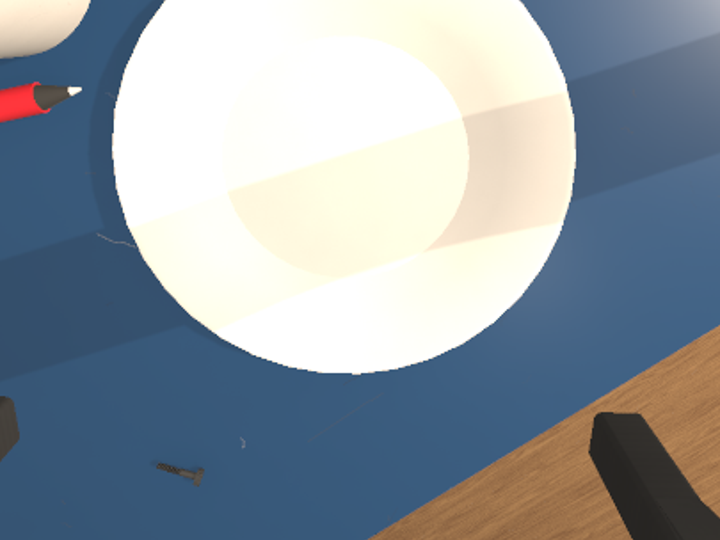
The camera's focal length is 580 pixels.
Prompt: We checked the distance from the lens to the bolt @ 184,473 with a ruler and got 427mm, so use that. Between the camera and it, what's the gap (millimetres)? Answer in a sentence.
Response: The range from the camera to the bolt @ 184,473 is 427mm.

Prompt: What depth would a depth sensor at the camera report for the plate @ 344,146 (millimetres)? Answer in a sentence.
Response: The plate @ 344,146 sits 335mm from the camera.

